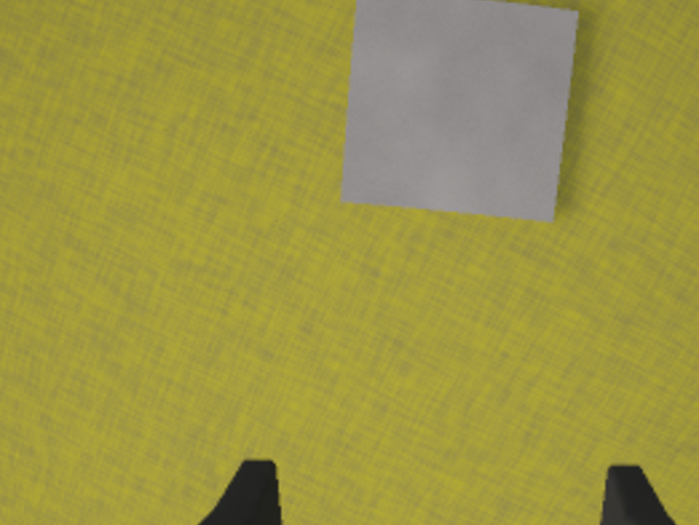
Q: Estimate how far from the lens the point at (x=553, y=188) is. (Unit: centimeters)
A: Approximately 26.5 centimetres.
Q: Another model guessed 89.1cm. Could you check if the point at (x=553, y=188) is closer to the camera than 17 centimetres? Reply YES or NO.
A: NO.
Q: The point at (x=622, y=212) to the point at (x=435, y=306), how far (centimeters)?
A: Approximately 7.1 centimetres.
